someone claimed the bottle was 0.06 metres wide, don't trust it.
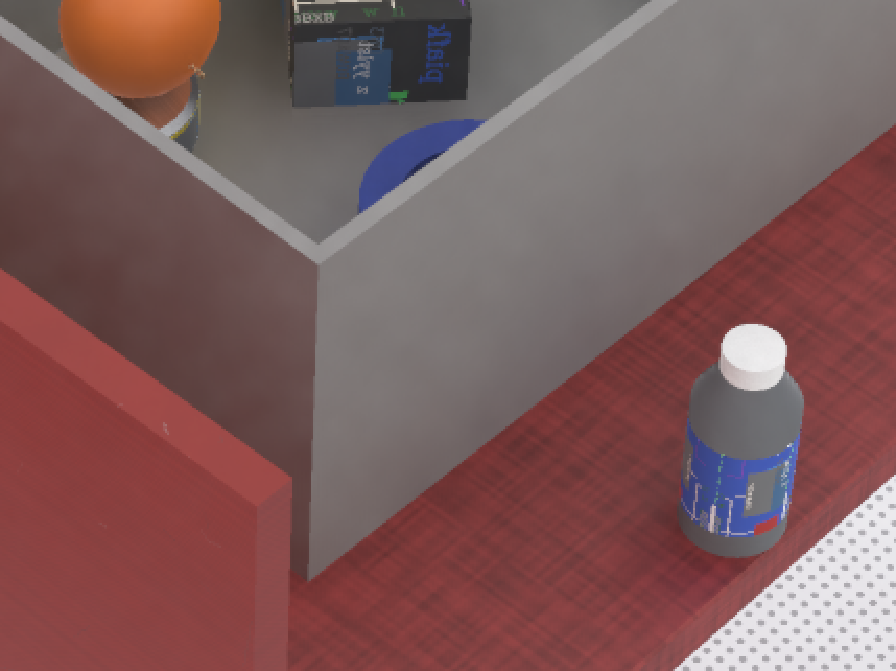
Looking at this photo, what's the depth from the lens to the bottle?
2.23 metres

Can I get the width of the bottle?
0.05 metres

